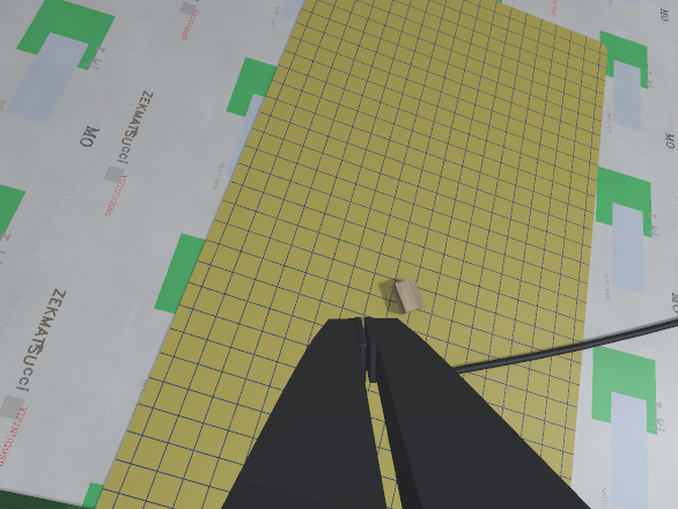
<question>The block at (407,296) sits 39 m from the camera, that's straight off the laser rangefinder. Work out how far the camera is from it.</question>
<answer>About 39 cm, going by the photo. Is 39 m a typo?</answer>
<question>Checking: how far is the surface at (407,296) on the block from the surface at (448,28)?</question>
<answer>~33 cm</answer>
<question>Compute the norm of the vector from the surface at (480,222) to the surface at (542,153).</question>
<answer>~12 cm</answer>
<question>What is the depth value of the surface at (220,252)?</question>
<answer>~38 cm</answer>
